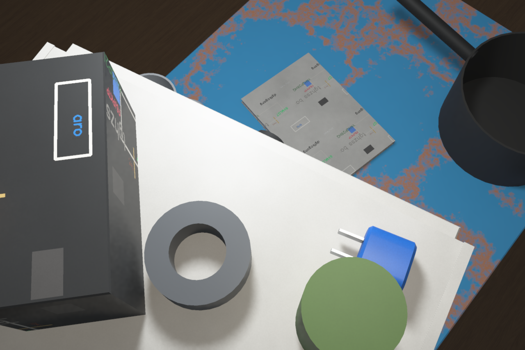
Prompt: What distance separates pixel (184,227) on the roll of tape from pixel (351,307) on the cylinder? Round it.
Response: A string stretched from pixel (184,227) on the roll of tape to pixel (351,307) on the cylinder would measure 11 cm.

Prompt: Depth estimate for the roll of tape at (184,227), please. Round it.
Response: The camera depth at the roll of tape at (184,227) is 30 cm.

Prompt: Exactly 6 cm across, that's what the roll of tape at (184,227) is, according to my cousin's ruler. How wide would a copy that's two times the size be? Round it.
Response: That comes to 12 cm.

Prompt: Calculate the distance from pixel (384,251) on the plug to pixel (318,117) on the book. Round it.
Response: A straight line from pixel (384,251) on the plug to pixel (318,117) on the book would be 57 cm long.

